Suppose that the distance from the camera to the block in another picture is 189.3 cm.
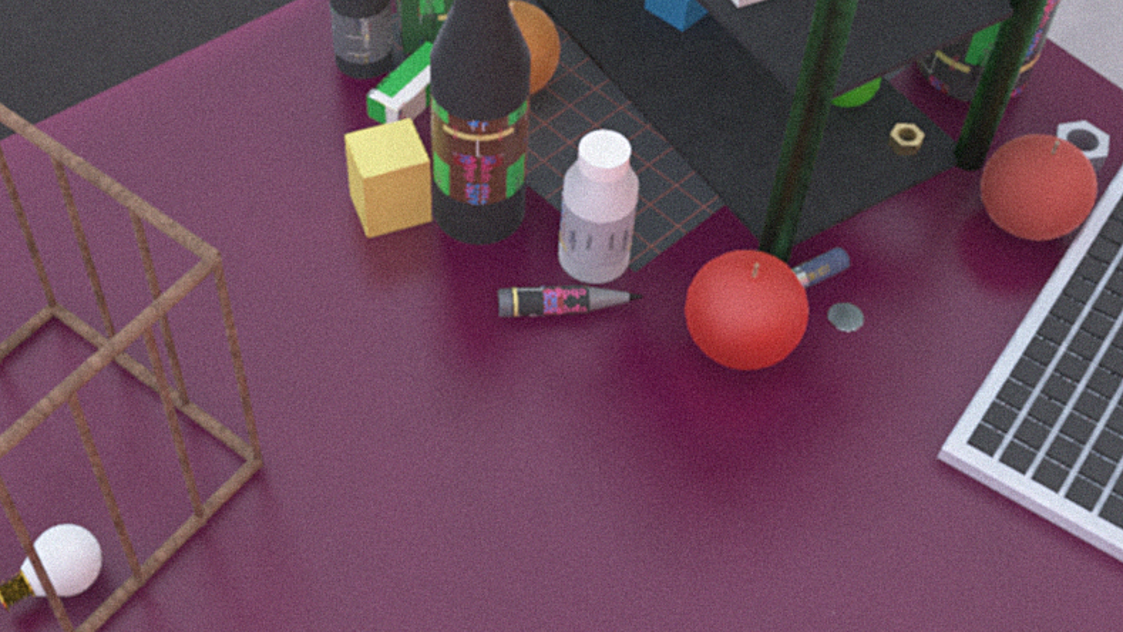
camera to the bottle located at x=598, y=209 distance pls Around 88.3 cm.
